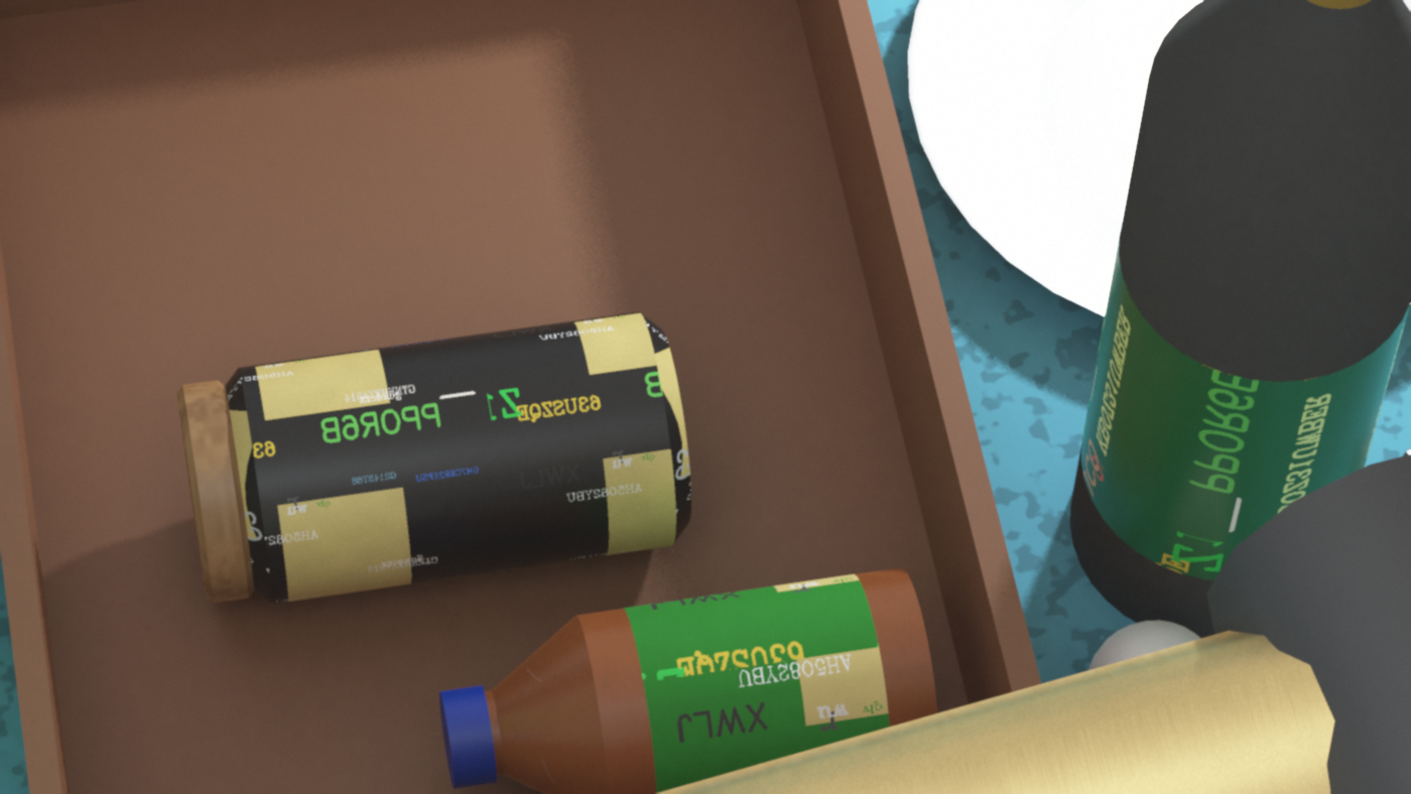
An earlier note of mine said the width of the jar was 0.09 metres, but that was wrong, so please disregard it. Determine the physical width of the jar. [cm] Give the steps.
Depth ~ 143.5 cm
Edge pixels: (421, 343), (454, 576)
Size in the image = sqrt((454 - 421)**2 + (576 - 343)**2) = 235 px
Focal length ~ 4610 px
Physical size = depth * size in the image / focal length = 143.5 * 235 / 4610 = 7.3 cm
